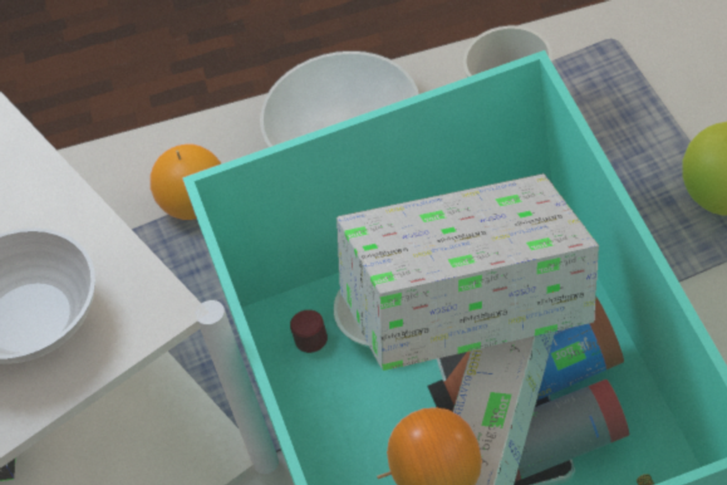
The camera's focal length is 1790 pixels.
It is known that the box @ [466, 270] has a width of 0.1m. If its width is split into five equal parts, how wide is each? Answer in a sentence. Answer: Going by the figure you gave, it's 0.02m.
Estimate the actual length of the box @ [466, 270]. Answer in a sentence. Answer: The true length of the box @ [466, 270], not its pixel size, is 0.16m.
